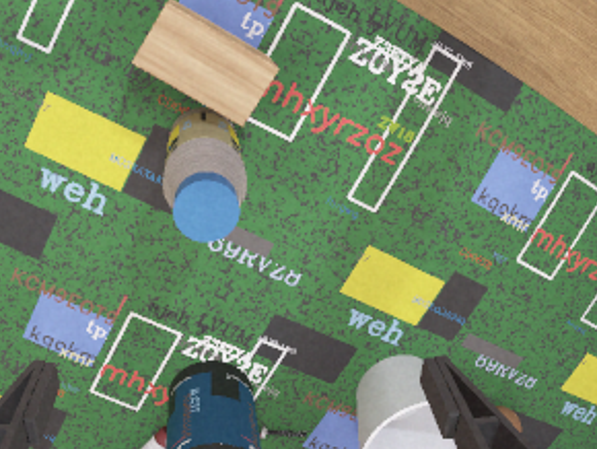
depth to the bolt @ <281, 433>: 497mm.
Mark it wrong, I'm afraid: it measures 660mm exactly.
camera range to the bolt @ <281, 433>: 660mm.
